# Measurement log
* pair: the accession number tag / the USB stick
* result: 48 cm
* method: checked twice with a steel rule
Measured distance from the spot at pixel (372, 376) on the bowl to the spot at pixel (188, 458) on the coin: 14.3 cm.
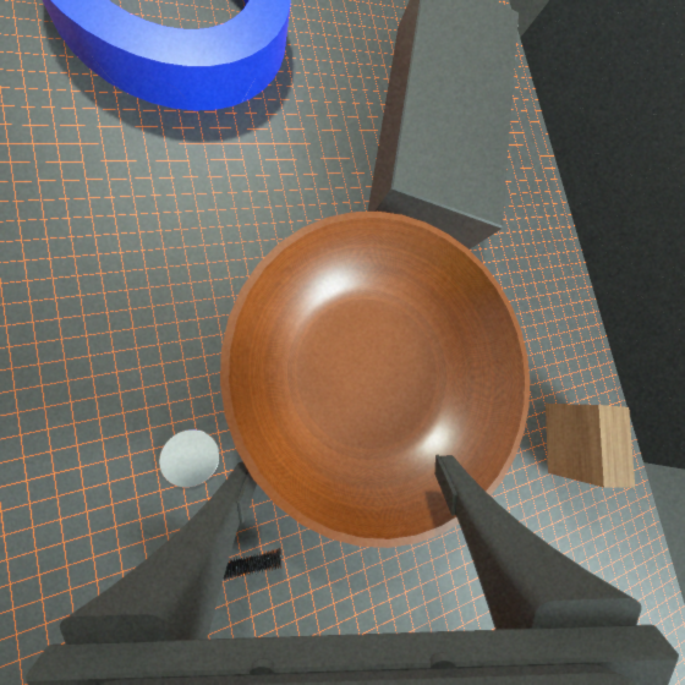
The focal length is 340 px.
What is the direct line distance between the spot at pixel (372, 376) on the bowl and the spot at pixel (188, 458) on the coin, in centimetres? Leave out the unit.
14.3
